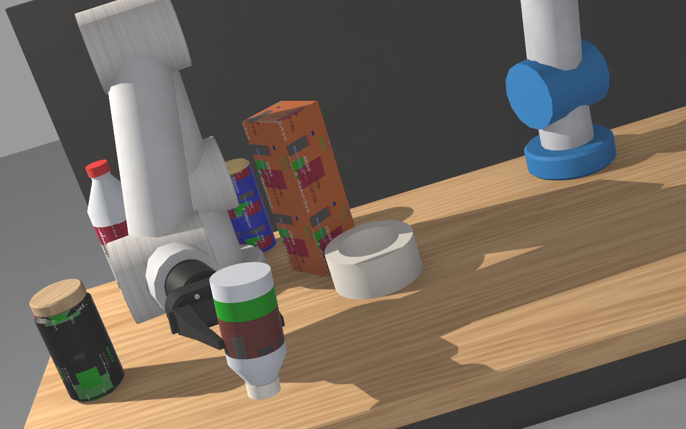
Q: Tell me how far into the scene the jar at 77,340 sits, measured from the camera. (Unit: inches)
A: Roughly 38.5 in.
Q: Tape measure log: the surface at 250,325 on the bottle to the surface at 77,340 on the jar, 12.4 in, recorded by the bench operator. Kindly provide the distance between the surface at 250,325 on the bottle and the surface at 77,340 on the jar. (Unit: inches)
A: 12.4 in, as you mentioned.
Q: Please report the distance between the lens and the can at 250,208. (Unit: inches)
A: Depth: 48 in.
